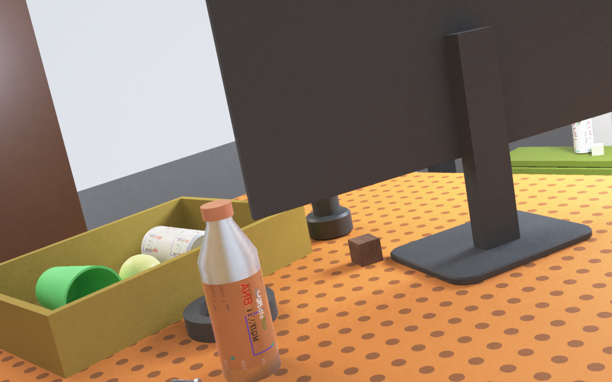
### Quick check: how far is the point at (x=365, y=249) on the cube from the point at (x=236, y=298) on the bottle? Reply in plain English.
Close to 31 centimeters.

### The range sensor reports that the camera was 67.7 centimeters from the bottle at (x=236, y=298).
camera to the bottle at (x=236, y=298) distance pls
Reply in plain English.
The camera is 67.7 centimeters from the bottle at (x=236, y=298).

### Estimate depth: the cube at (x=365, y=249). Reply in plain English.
Depth: 95 centimeters.

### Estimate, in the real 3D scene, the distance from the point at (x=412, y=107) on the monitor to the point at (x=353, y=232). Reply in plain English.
It comes to 30.9 centimeters.

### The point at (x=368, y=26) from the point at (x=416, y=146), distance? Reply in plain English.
Straight line: 15.5 centimeters.

